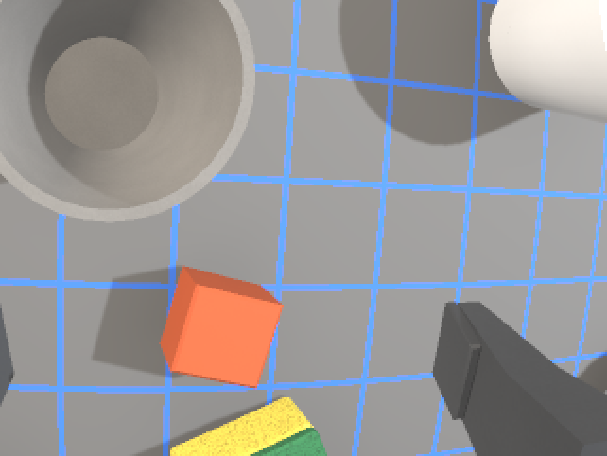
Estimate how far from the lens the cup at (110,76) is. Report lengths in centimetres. 22.3 cm
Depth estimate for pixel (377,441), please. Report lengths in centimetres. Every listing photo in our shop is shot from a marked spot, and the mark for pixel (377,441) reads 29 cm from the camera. 29 cm
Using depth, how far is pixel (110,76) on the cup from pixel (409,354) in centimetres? 17.6 cm
